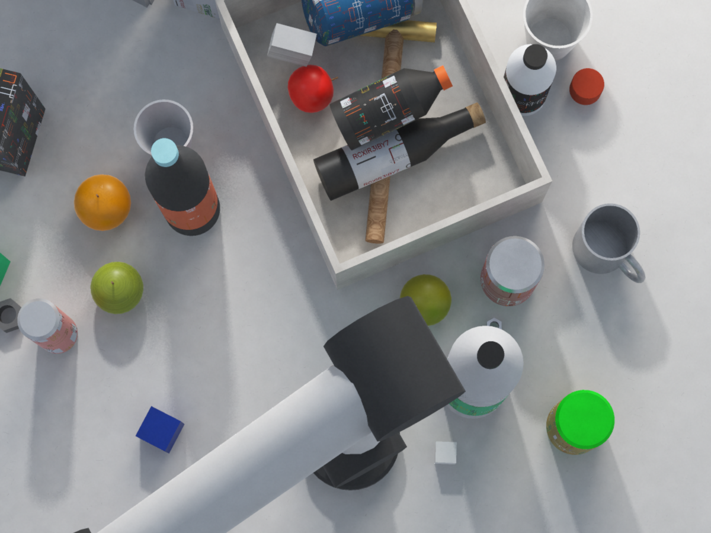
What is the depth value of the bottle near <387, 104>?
Depth: 2.03m.
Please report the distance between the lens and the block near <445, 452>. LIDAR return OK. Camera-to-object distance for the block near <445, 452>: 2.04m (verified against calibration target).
You said it's 2.04m.
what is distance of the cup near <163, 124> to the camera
The depth is 2.13m.
